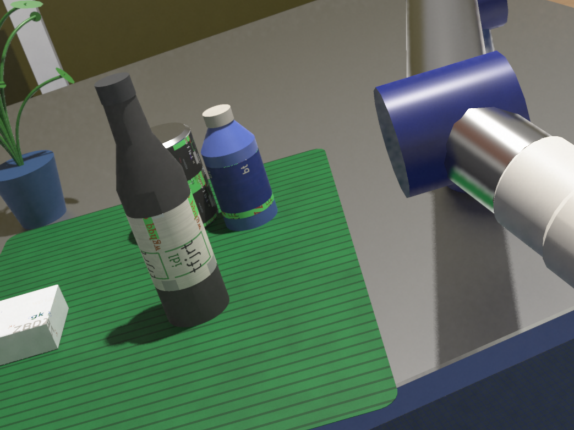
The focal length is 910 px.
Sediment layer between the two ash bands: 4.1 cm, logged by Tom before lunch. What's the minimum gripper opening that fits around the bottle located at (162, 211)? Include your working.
Distance from the camera ≈ 78.2 cm
Opposite edges: (125, 211), (189, 186)
Apparent span = √((189 − 125)² + (211 − 186)²) = 69 px
True span = distance from the camera × apparent span / focal length = 78.2 × 69 / 910 = 5.9 cm
